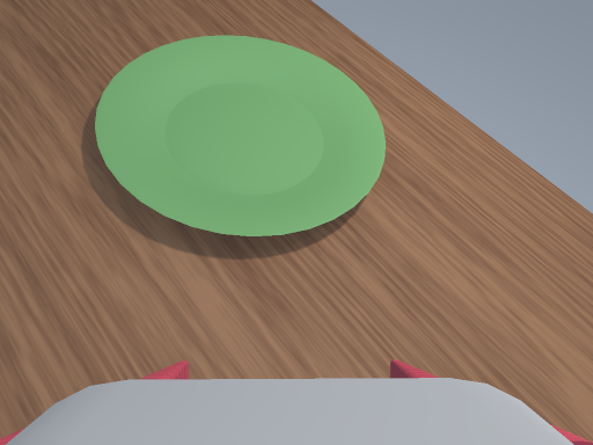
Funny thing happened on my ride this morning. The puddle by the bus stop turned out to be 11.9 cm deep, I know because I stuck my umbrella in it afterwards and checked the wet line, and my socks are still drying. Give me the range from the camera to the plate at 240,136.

38.6 cm

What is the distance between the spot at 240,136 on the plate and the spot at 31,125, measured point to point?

16.6 cm

